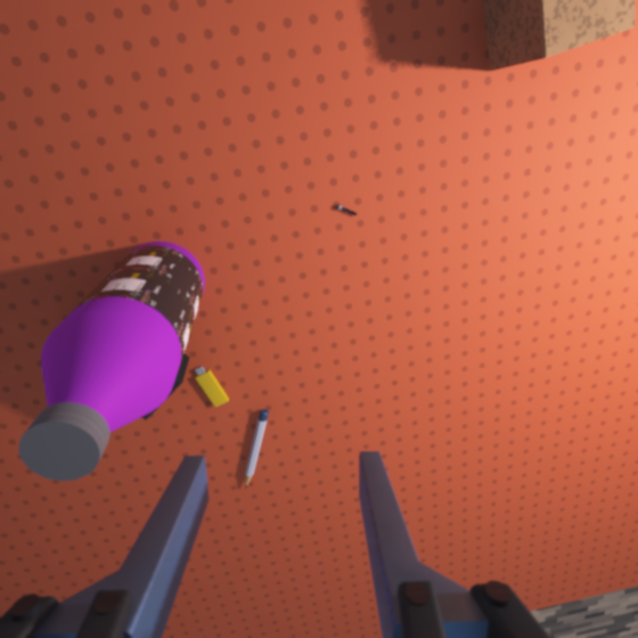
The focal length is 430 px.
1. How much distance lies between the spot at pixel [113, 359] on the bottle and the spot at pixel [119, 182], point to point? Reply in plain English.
About 18.8 cm.
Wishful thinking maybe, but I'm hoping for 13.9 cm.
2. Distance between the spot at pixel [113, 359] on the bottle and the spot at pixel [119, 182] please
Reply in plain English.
Approximately 18.8 cm.
